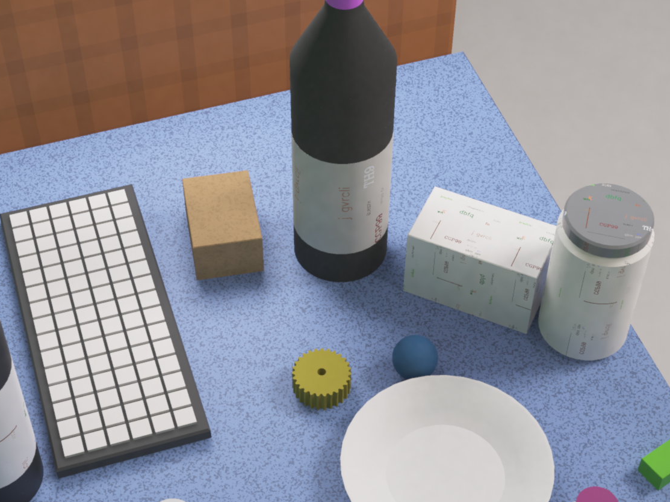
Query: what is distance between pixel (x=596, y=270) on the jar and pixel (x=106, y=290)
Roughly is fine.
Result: 44 centimeters.
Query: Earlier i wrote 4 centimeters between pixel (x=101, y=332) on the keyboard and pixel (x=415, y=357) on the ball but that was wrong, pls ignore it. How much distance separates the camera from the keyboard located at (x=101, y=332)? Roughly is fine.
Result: 118 centimeters.
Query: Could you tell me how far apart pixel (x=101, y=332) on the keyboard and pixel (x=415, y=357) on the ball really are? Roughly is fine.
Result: 28 centimeters.
